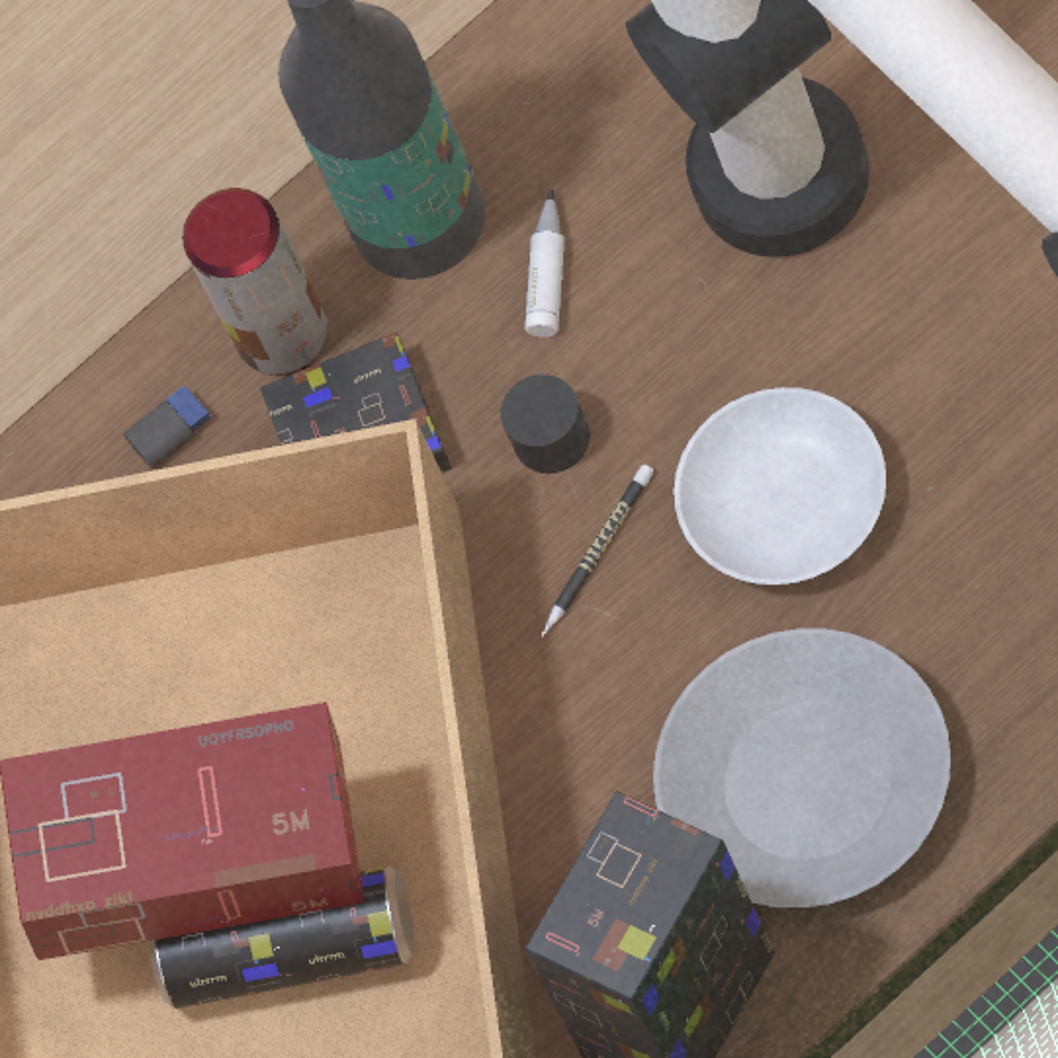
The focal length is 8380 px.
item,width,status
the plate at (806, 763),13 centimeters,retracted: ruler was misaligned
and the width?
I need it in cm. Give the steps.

Distance from the camera ≈ 444.7 cm
Edge pixels: (710, 664), (905, 859)
Size in pixels = √((905 − 710)² + (859 − 664)²) = 276 px
Real size = distance from the camera × size in pixels ÷ focal length = 444.7 × 276 ÷ 8380 = 14.6 cm
